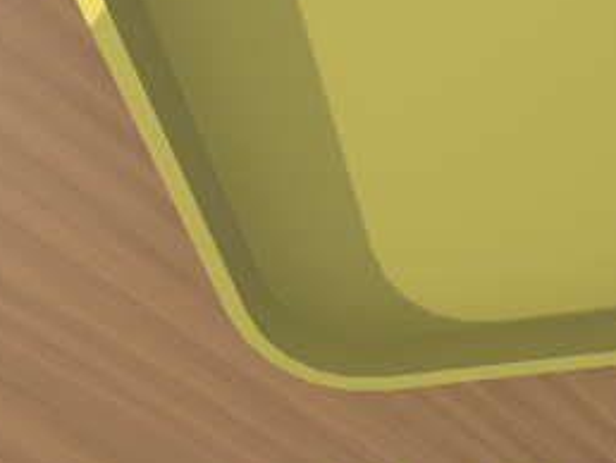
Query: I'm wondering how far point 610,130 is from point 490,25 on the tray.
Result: It's about 38 millimetres.
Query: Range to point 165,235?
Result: Approximately 216 millimetres.
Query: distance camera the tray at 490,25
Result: 164 millimetres or so.
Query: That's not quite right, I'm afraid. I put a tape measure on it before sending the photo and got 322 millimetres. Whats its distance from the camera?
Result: The camera is 322 millimetres from the tray at 490,25.
